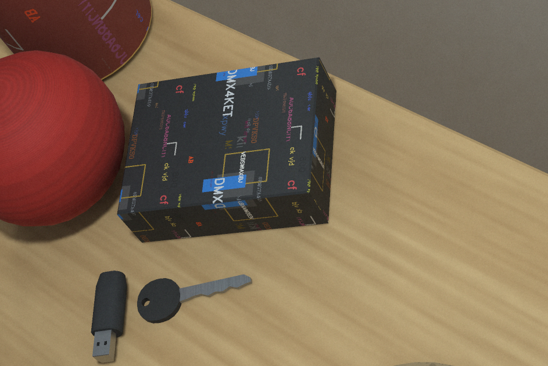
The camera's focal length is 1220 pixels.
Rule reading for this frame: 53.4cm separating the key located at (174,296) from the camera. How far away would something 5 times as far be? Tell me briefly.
It works out to 267cm.
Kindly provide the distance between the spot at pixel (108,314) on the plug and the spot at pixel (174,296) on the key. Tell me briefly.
It comes to 3cm.
